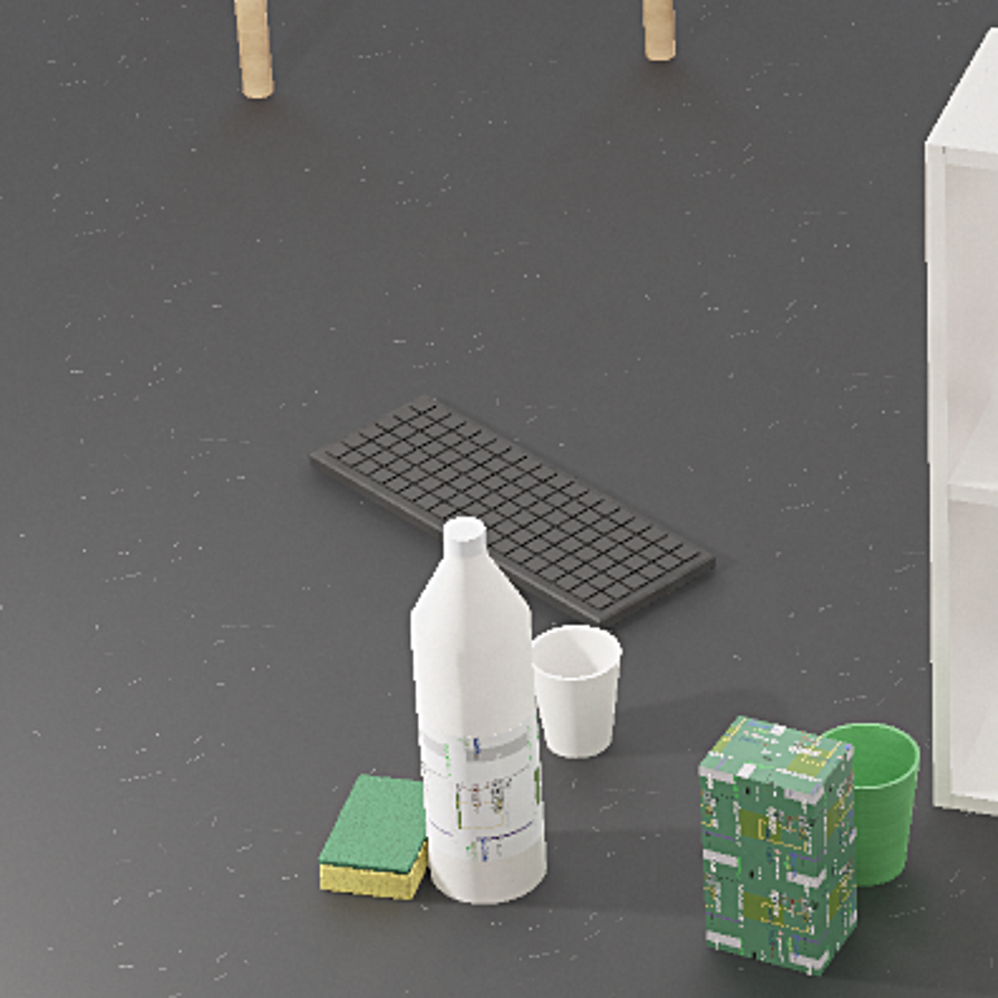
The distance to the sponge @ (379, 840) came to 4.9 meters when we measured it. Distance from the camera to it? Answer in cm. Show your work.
Distance from the camera ≈ 490.0 cm (your figure)
There's nothing to calculate: the depth is 490.0 cm.
